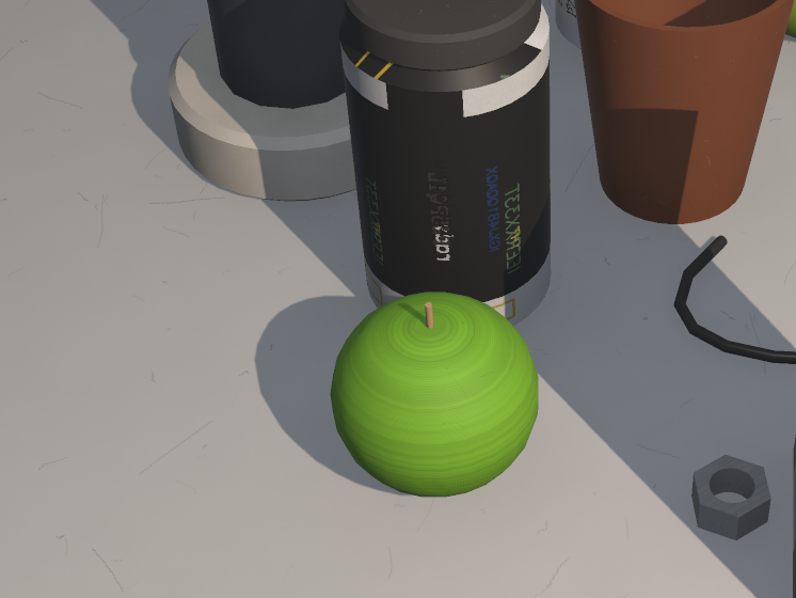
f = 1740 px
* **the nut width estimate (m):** 0.028
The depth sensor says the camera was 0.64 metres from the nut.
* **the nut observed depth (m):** 0.64
